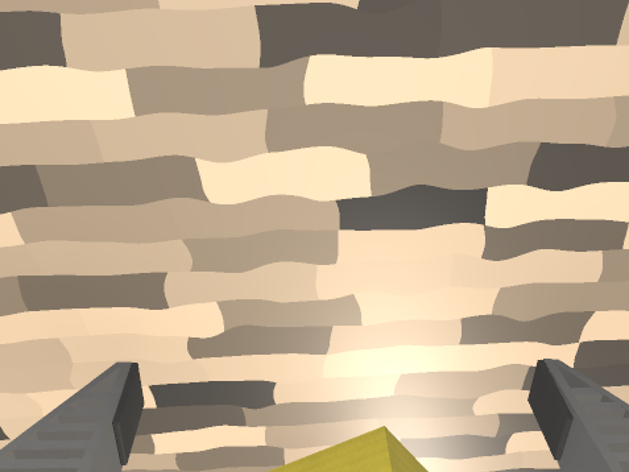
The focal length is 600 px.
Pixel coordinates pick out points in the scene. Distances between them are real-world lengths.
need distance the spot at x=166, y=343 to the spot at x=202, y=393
Close to 20 millimeters.
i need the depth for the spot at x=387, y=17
Roughly 97 millimeters from the viewpoint.
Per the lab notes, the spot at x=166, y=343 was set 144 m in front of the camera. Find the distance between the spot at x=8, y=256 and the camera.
I'd say 125 millimeters.
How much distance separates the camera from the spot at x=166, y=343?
That 144 m doesn't fit this picture. I'd estimate 144 millimeters.
